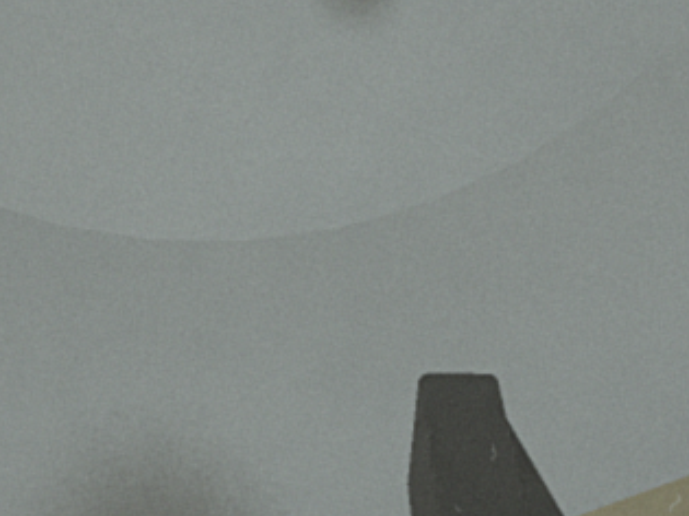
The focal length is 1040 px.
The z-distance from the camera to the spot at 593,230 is 135mm.
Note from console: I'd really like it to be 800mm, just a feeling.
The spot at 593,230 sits 135mm from the camera.
